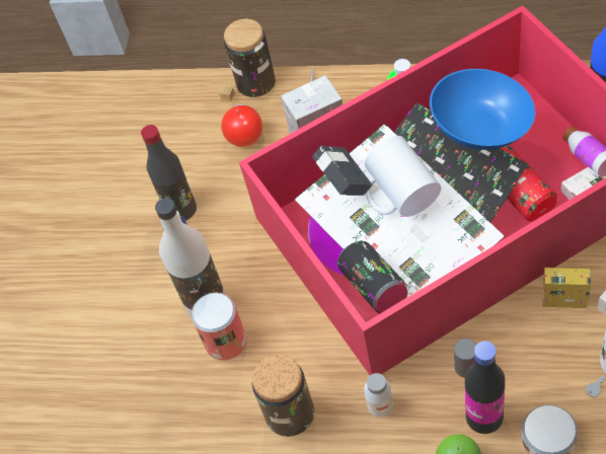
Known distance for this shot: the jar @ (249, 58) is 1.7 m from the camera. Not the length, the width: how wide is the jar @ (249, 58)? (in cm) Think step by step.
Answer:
Depth = 170.0 cm (from the question)
Edges: (230, 62), (269, 53)
Size in pixels = sqrt((269 - 230)**2 + (62 - 53)**2) = 40 px
Focal length ~ 1070 px
Actual size = depth * size in pixels / focal length = 170.0 * 40 / 1070 = 6.4 cm
